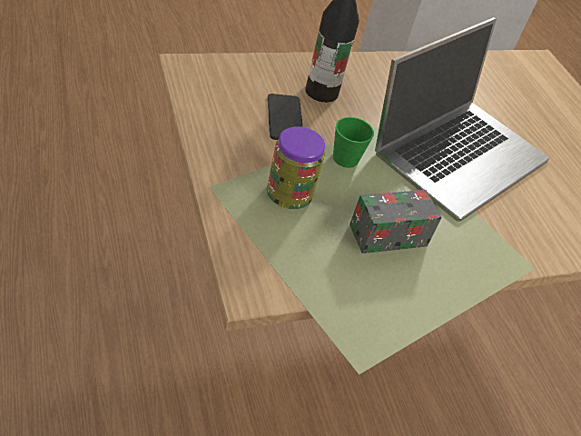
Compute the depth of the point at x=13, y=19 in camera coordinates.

roughly 2540 mm

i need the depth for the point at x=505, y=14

roughly 2216 mm

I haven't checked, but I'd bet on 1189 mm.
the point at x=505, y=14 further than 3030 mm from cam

nope

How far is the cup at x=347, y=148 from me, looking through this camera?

roughly 1263 mm

